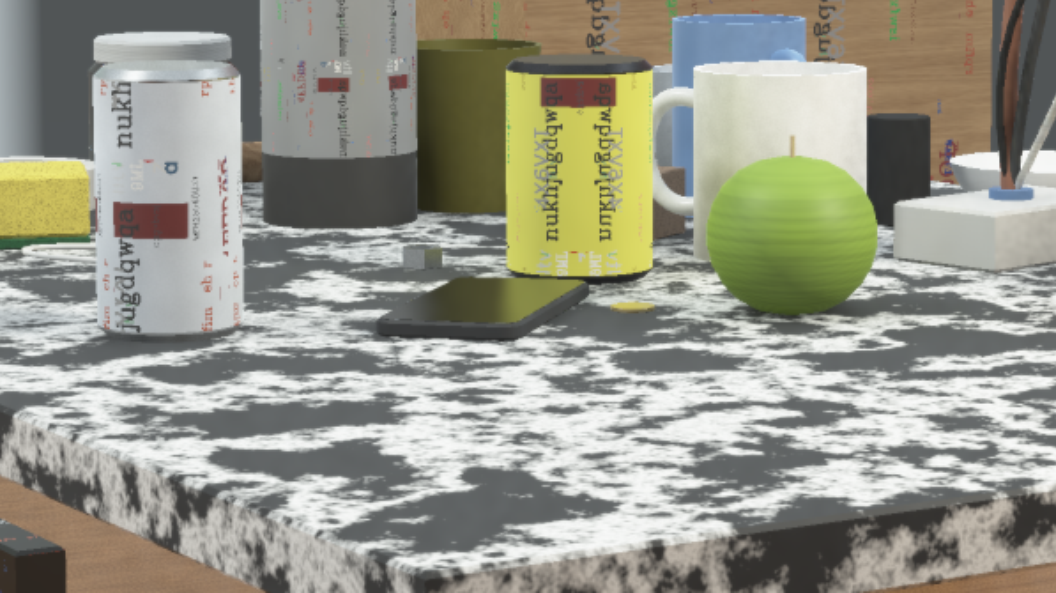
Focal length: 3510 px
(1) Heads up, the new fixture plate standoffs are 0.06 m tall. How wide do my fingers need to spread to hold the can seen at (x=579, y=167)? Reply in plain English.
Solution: Probably around 0.07 m.
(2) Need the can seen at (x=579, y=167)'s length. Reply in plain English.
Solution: My estimate is 0.11 m.
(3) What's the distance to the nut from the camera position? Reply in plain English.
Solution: About 1.8 m from the camera.
